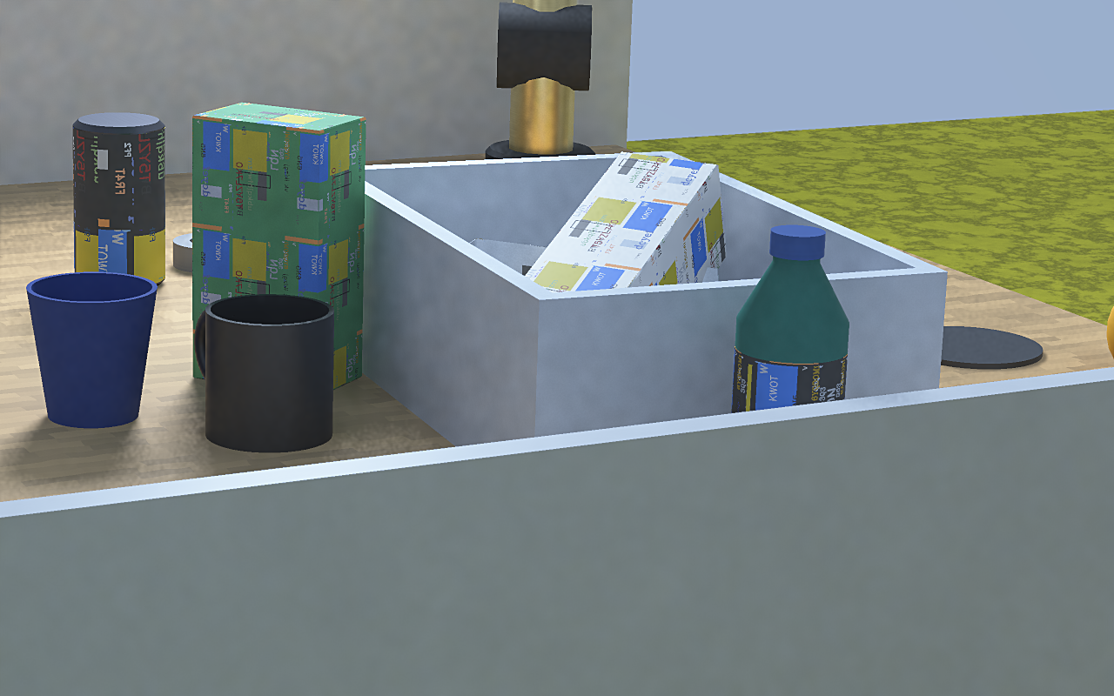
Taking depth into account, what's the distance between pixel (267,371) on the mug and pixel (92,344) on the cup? Around 0.4 ft, point to point.
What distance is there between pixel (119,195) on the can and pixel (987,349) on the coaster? The distance is about 2.1 ft.
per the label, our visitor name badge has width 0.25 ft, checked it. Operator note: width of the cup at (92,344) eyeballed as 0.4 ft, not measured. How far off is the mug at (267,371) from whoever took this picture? The mug at (267,371) sits about 5.2 ft away.
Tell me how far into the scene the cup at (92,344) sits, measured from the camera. Close to 5.3 ft.
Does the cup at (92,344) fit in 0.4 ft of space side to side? yes
